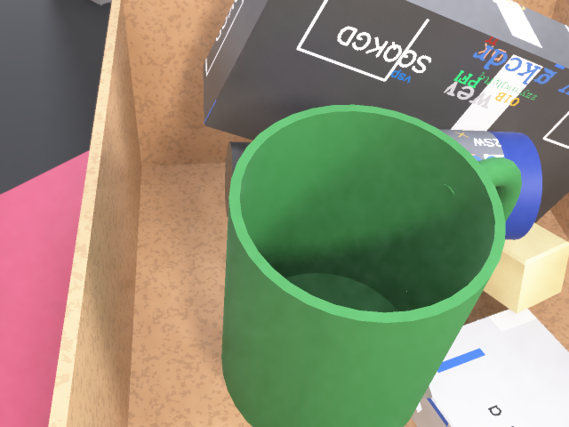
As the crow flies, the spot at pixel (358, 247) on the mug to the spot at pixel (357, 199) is 0.028 m.
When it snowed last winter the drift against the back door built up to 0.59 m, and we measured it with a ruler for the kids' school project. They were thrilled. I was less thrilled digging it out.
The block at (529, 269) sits 0.33 m from the camera.
